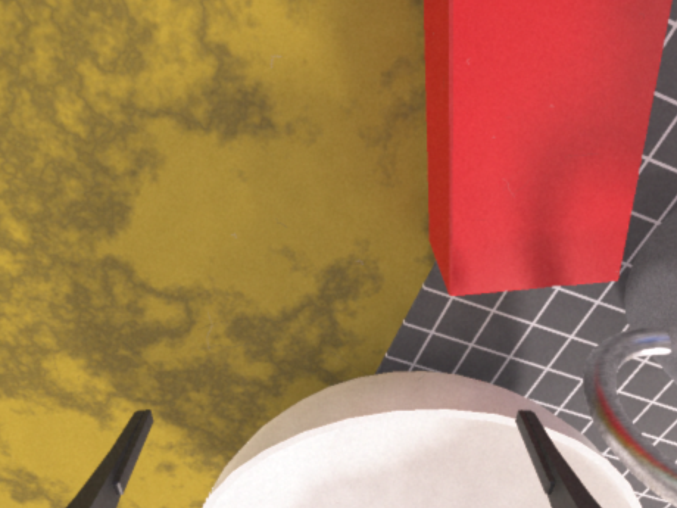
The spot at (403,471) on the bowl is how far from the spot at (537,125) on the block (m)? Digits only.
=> 0.182
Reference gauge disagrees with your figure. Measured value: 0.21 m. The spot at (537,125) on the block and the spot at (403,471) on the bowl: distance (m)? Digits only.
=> 0.21
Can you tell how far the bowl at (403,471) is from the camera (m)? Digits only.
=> 0.273
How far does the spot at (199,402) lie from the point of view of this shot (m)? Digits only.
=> 0.259
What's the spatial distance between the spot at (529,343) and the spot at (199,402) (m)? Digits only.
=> 0.175
